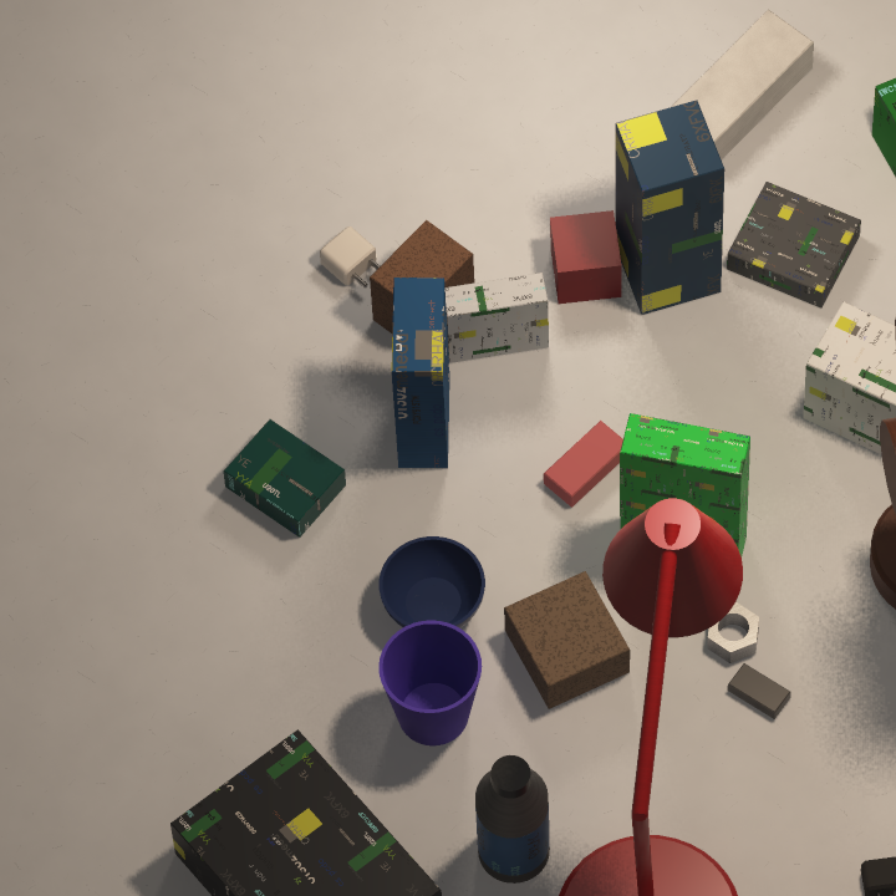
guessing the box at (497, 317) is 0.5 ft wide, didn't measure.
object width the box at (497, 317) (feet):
0.3
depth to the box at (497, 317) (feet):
15.3
